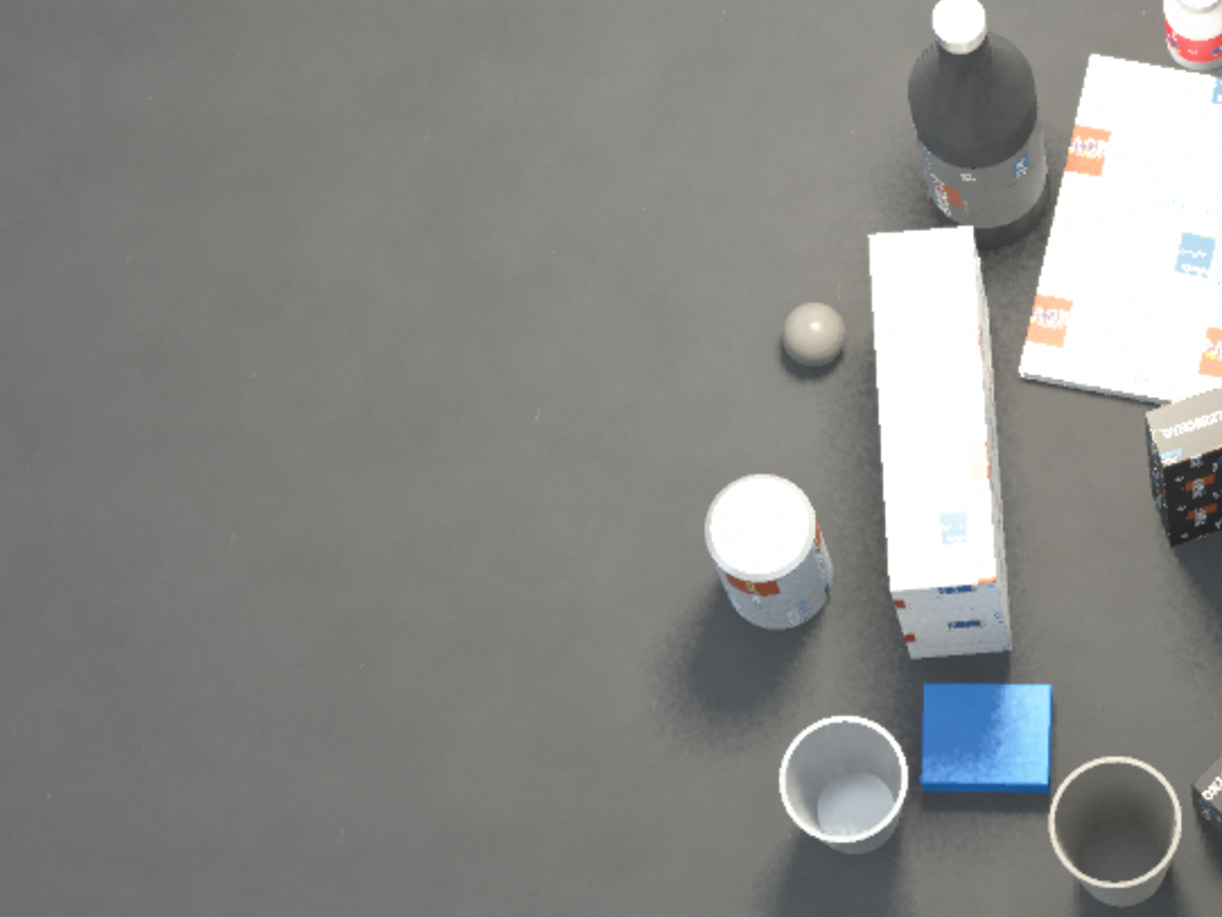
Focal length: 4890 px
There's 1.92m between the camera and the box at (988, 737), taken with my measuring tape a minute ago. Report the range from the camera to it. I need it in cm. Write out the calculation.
Distance = 192.0 cm (given)
So the depth is 192.0 cm.
